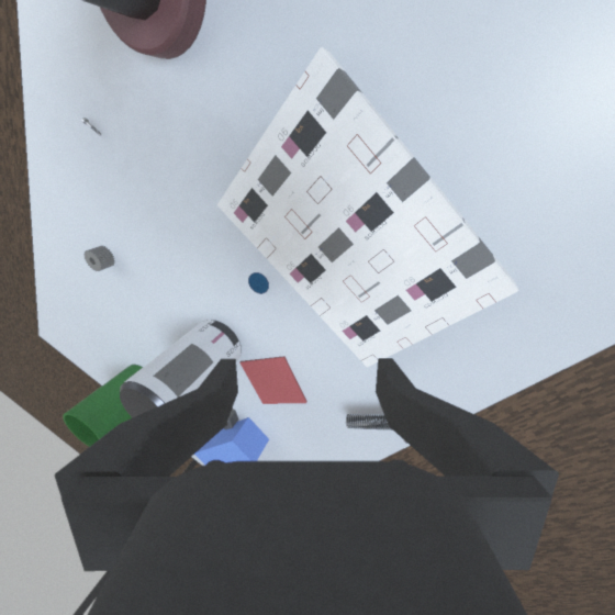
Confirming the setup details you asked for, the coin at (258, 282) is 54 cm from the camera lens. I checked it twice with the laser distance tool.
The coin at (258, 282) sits 54 cm from the camera.
